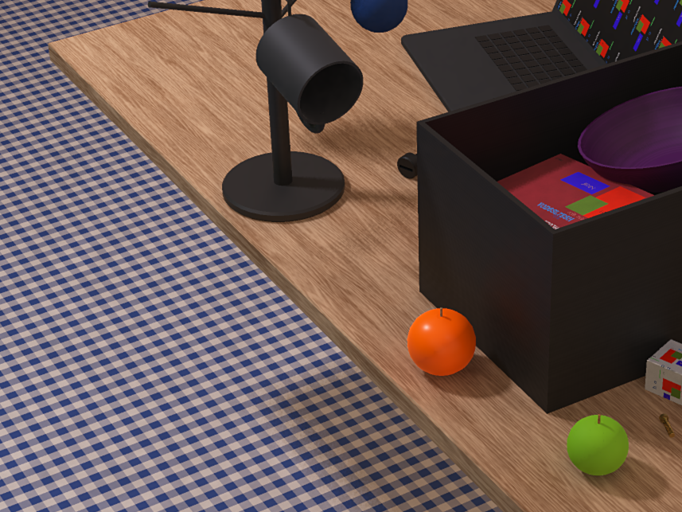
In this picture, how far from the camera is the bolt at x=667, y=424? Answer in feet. About 5.9 feet.
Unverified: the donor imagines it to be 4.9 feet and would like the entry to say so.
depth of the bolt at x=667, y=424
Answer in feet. About 5.9 feet.
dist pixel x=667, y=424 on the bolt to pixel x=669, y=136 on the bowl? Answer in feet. About 1.2 feet.
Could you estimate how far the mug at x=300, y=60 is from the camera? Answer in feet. About 6.3 feet.
